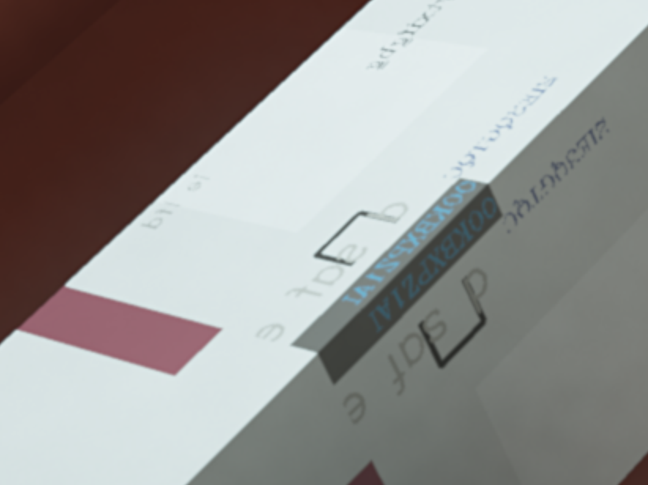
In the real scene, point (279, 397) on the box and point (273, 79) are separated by 16 centimeters, point to point.
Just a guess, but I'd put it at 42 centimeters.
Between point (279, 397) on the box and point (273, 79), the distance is 16 centimeters.
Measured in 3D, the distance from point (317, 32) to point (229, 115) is 3 centimeters.
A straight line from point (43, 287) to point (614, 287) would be 12 centimeters long.
